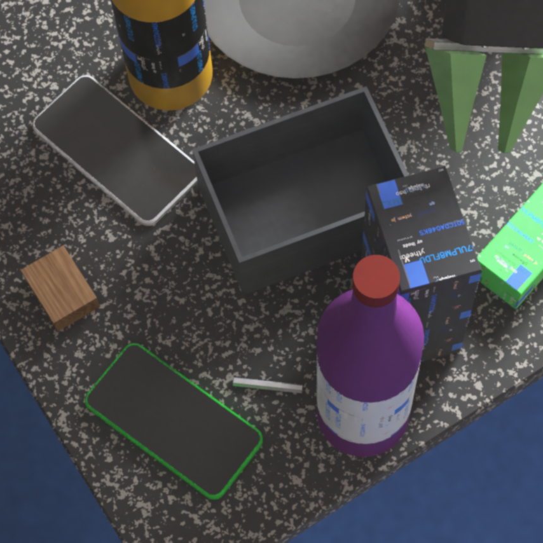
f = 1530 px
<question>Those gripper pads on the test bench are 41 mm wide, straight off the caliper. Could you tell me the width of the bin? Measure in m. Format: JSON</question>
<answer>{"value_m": 0.16}</answer>
